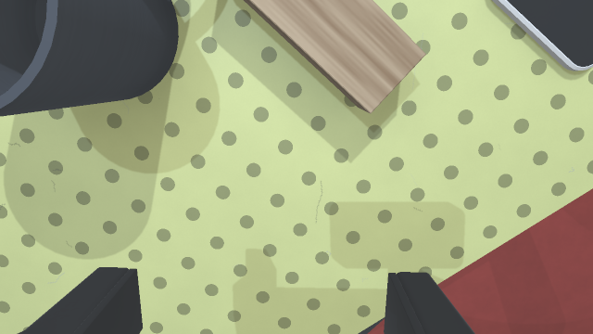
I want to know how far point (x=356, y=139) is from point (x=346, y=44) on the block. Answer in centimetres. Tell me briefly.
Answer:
Just about 6.6 centimetres.
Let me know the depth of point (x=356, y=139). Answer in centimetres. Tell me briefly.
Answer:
About 22.5 centimetres from the camera.
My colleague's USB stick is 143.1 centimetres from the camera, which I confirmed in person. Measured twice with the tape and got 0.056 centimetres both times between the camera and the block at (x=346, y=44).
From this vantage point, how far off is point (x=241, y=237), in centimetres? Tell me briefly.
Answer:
Point (x=241, y=237) sits about 24 centimetres away.
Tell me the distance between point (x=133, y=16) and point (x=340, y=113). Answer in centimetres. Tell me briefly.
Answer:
Just about 11.9 centimetres.
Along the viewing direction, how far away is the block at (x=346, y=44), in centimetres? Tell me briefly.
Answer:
It looks closer to 17.4 centimetres, so I'd double-check that 0.056 centimetres.
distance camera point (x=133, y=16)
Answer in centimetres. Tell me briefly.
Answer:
Close to 15.3 centimetres.
